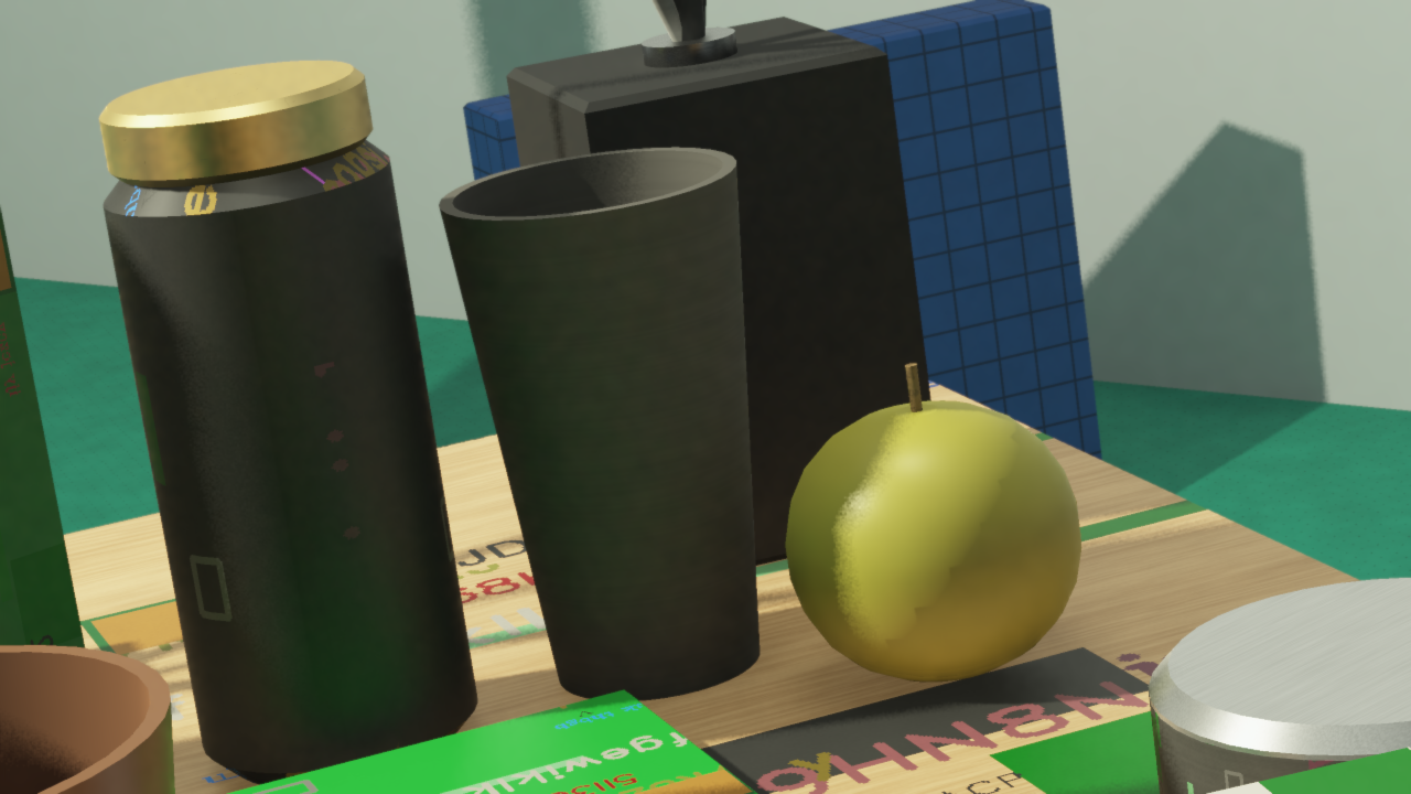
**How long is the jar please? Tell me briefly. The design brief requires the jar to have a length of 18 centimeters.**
Looks like 14.8 centimeters.

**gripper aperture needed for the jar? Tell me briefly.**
About 6 centimeters.

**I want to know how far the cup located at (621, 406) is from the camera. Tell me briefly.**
Somewhere near 77.4 centimeters.

